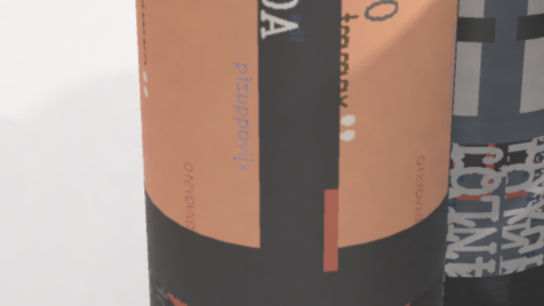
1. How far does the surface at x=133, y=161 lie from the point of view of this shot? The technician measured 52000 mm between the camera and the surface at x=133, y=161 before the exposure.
That 52000 mm doesn't fit this picture. I'd estimate 436 mm.
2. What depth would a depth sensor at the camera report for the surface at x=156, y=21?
253 mm from the camera.
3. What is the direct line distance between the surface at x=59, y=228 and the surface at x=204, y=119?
159 mm
